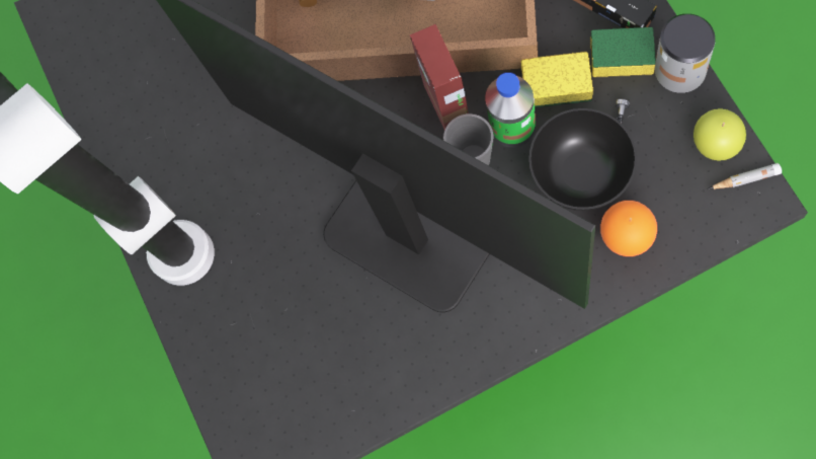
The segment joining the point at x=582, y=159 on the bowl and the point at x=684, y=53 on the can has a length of 0.21 m.
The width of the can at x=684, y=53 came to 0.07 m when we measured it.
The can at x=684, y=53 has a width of 0.07 m.
